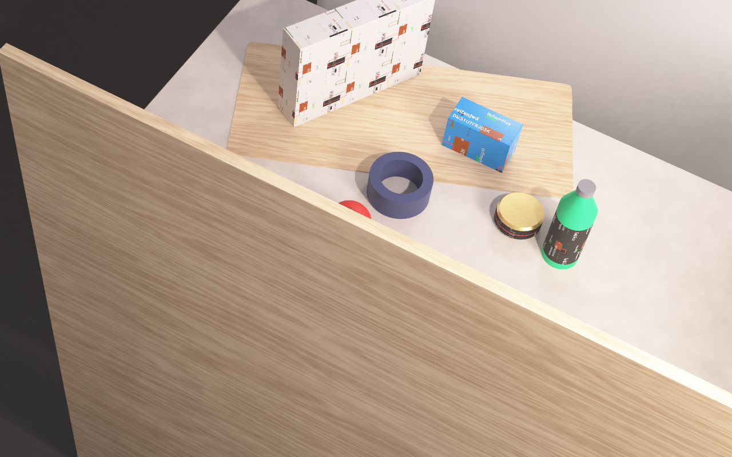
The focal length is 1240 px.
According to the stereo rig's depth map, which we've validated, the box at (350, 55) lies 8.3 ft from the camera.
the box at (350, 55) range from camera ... 8.3 ft
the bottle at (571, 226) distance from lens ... 7.7 ft
